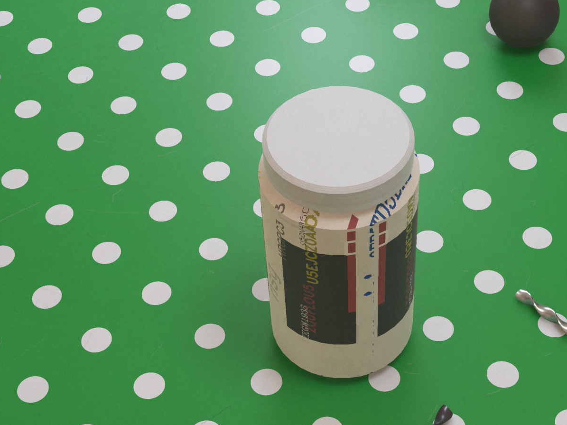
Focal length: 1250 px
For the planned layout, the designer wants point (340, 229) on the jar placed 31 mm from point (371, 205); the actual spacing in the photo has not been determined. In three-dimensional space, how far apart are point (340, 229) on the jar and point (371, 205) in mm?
Approximately 16 mm.
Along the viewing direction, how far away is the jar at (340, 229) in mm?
Roughly 495 mm.
